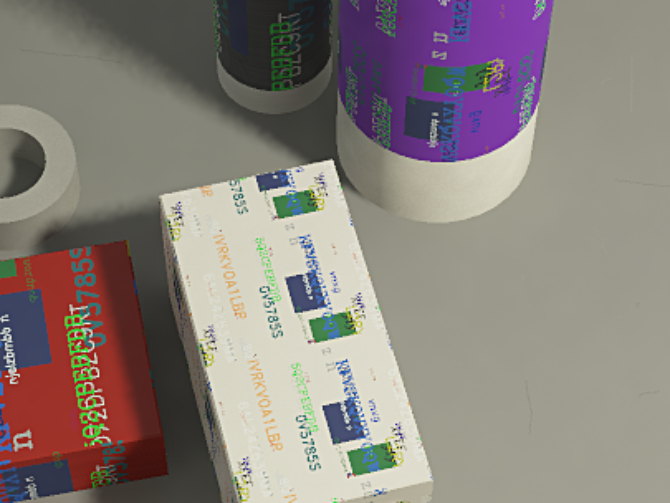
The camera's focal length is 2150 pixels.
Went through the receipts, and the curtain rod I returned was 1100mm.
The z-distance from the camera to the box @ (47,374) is 743mm.
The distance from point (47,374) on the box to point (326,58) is 177mm.
